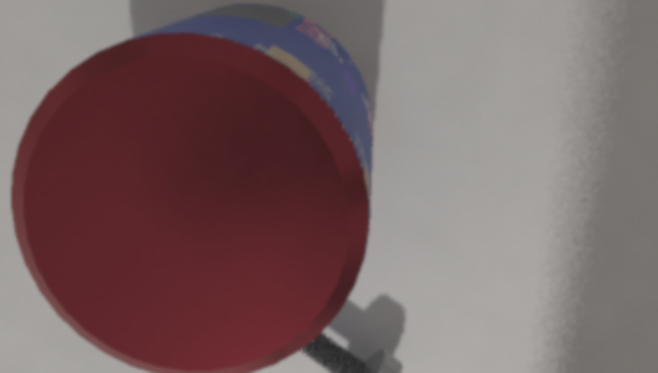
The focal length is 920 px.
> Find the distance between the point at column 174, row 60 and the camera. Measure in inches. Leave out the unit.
7.1
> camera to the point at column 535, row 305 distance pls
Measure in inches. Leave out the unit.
11.9
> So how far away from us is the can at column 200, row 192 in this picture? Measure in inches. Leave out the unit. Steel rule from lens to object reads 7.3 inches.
7.3
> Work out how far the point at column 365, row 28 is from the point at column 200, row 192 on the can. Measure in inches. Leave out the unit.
4.6
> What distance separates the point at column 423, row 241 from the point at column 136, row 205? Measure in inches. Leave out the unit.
5.3
